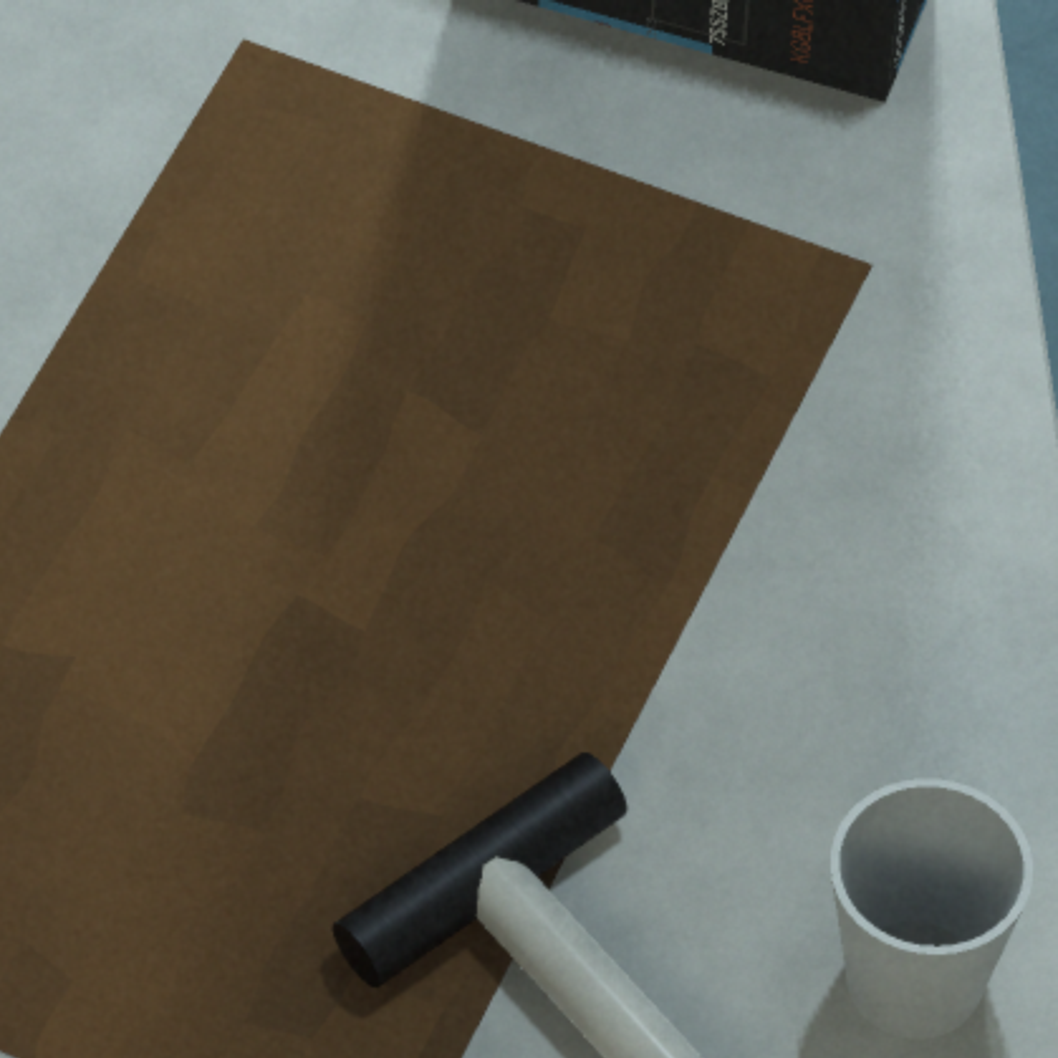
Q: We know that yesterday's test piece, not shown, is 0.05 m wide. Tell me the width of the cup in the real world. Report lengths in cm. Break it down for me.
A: Depth ≈ 169.1 cm
Edge pixels: (840, 920), (1028, 893)
Span in pixels = √((1028 - 840)² + (920 - 893)²) = 190 px
Focal length ≈ 5110 px
Real span = depth × span in pixels / focal length = 169.1 × 190 / 5110 = 6.3 cm
